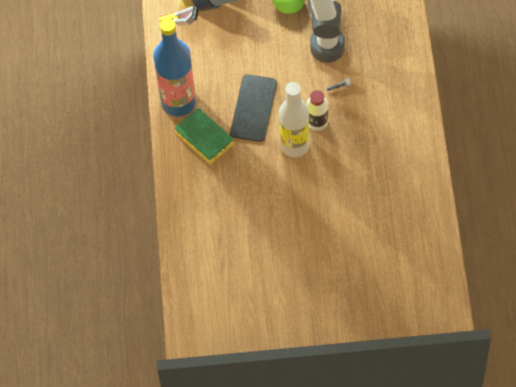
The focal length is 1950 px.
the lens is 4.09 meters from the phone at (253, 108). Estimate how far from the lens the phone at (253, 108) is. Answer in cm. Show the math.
Distance = 409.0 cm (as stated)
So the depth is 409.0 cm.
